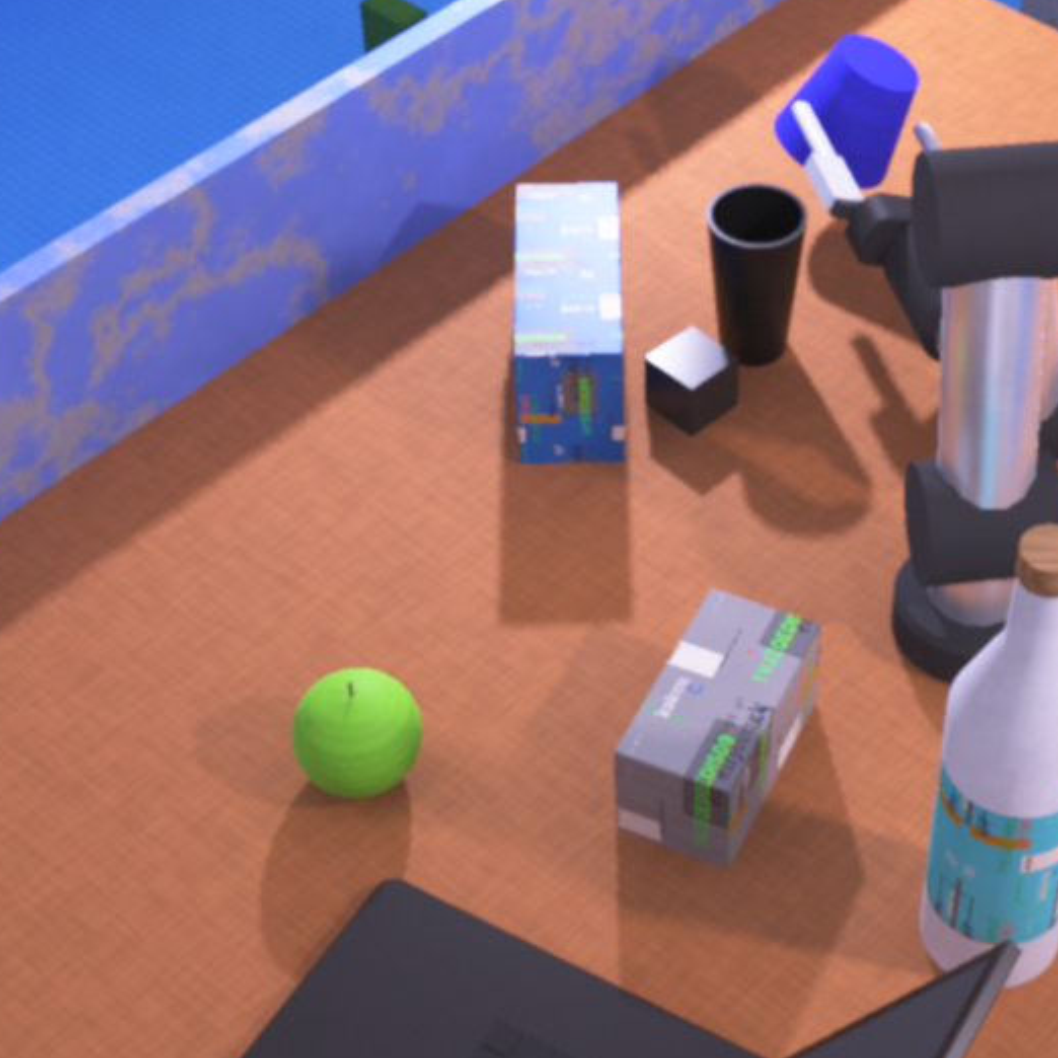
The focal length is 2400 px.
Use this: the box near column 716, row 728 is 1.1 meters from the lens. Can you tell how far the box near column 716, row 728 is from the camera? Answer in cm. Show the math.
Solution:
Depth: about 110.0 cm (from the question)
There's nothing to calculate: the depth is 110.0 cm.
